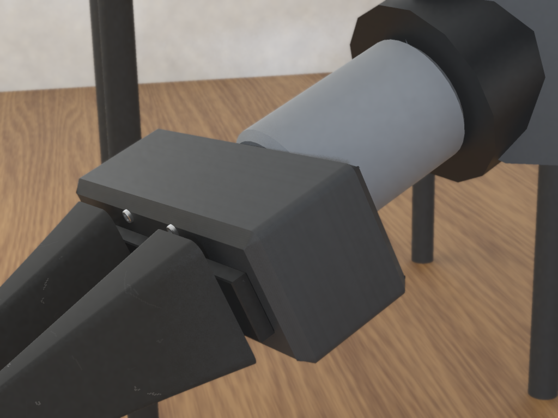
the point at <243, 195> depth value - 35.4 centimetres
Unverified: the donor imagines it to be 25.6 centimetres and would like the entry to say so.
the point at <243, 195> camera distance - 35.4 centimetres
